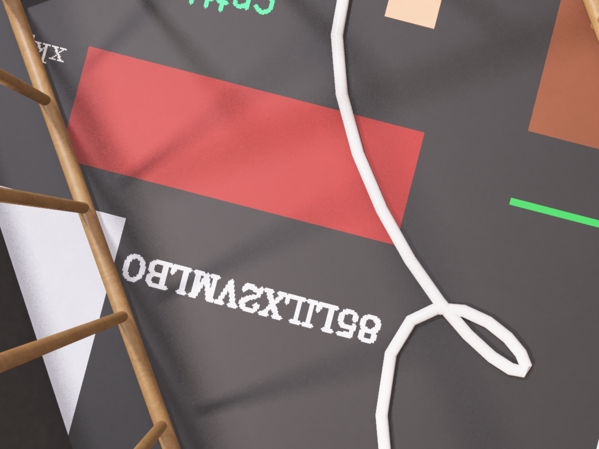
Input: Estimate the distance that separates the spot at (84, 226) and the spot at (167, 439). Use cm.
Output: 9.7 cm
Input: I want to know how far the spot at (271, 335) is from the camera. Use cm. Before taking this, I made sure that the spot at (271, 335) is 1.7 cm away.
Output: It looks closer to 32.7 cm, so I'd double-check that 1.7 cm.
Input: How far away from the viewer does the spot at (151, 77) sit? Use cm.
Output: 33.1 cm
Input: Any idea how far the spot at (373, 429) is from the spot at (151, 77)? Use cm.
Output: 18.2 cm
